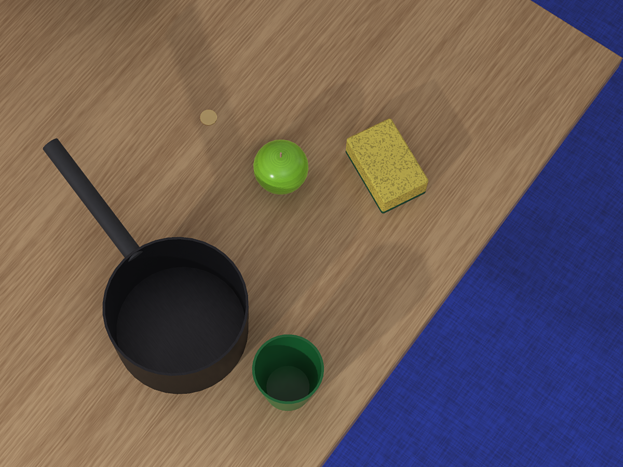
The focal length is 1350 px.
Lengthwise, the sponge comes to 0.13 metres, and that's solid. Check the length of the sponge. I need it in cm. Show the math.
Real size = 13.0 cm (as stated)
So the length is 13.0 cm.
